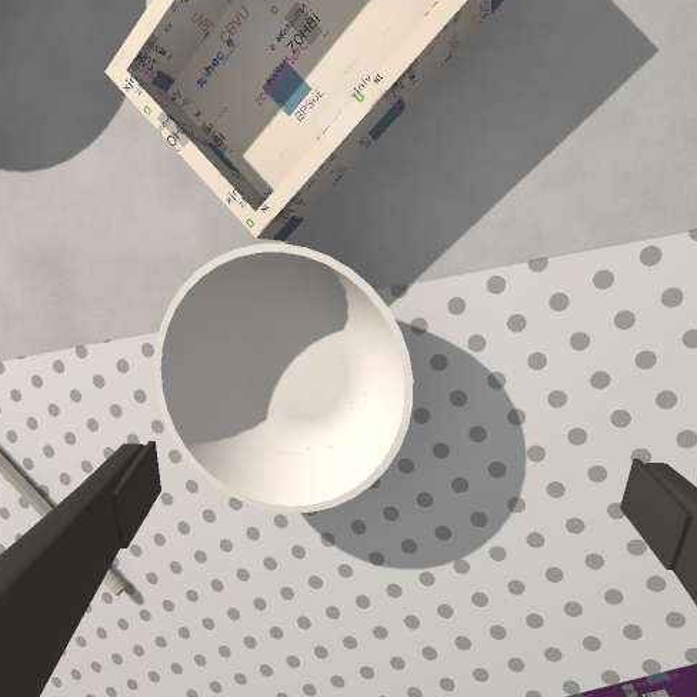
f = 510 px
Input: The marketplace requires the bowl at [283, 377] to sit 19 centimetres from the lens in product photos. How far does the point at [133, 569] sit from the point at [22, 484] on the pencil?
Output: 7.2 centimetres
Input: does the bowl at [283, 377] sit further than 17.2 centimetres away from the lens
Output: yep
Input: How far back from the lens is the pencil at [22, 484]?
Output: 26.3 centimetres
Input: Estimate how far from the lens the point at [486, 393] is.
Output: 20.3 centimetres
